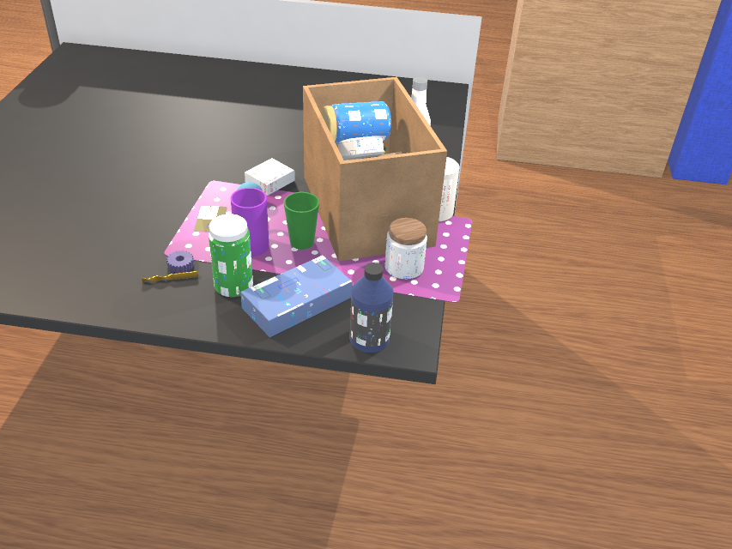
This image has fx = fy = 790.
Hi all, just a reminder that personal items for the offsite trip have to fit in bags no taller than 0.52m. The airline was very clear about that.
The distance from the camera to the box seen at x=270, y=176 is 1.68m.
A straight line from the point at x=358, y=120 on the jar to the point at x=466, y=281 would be 1m long.
